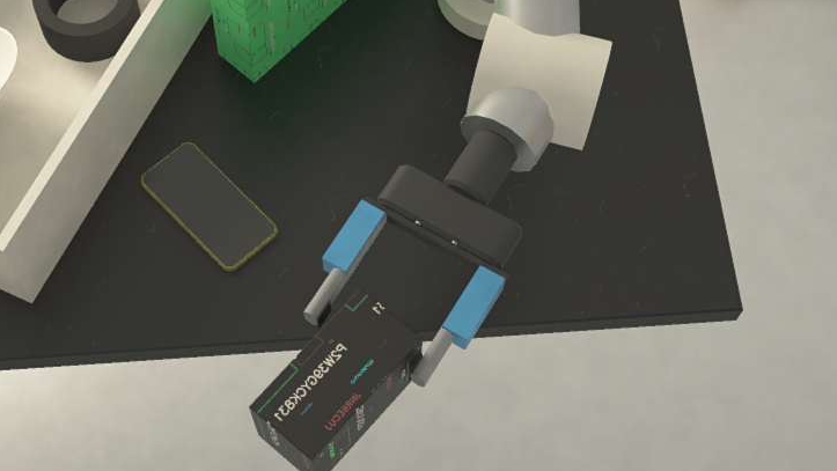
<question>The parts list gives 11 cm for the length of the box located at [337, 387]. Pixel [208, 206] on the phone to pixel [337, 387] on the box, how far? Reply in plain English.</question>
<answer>The distance from pixel [208, 206] on the phone to pixel [337, 387] on the box is 31.9 cm.</answer>
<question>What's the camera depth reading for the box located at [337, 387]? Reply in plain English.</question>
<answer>The range from the camera to the box located at [337, 387] is 80.2 cm.</answer>
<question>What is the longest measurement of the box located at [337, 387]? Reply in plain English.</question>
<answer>The span of the box located at [337, 387] along its longest direction is 11 cm.</answer>
